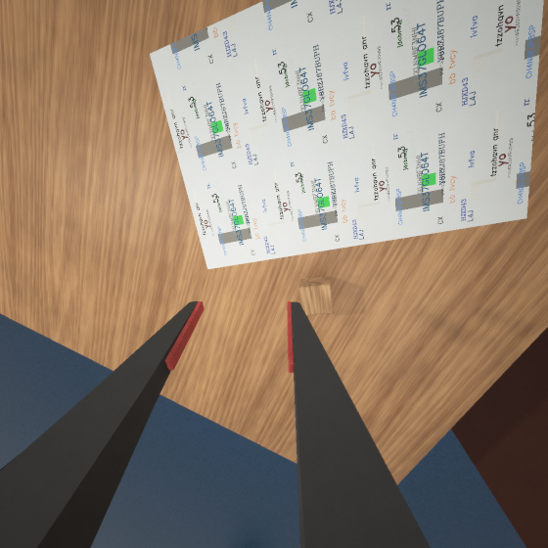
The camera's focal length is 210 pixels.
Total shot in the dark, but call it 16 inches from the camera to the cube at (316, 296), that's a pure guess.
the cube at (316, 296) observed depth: 7.7 inches
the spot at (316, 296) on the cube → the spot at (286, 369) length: 4.6 inches
